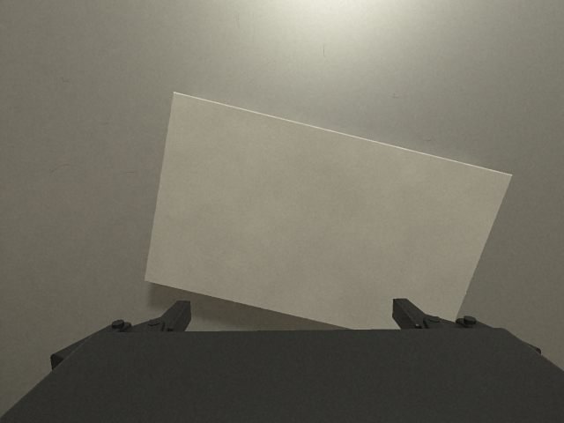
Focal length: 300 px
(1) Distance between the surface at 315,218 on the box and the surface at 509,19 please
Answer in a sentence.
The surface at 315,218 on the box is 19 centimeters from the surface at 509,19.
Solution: The distance from the surface at 315,218 on the box to the surface at 509,19 is 19 centimeters.
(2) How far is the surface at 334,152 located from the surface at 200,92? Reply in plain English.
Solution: Straight-line distance, the surface at 334,152 to the surface at 200,92: 10.8 centimeters.
